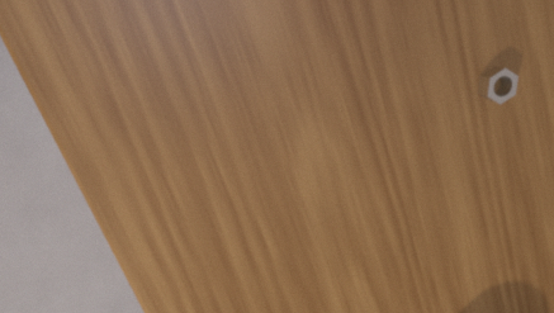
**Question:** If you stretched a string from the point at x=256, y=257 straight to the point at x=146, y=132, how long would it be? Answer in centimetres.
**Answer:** Roughly 7.3 cm.

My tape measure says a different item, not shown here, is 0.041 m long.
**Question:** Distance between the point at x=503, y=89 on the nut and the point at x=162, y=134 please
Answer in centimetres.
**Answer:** Roughly 14.2 cm.

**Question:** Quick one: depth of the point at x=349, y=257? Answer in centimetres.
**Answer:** Roughly 25 cm.

